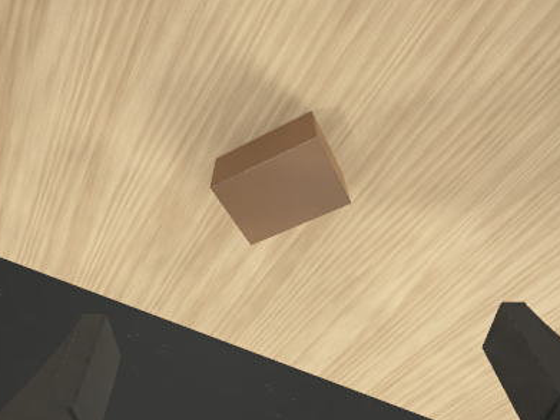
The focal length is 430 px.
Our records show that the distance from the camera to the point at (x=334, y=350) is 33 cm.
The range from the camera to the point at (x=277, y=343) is 32 cm.
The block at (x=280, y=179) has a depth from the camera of 21 cm.
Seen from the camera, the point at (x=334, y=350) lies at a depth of 33 cm.
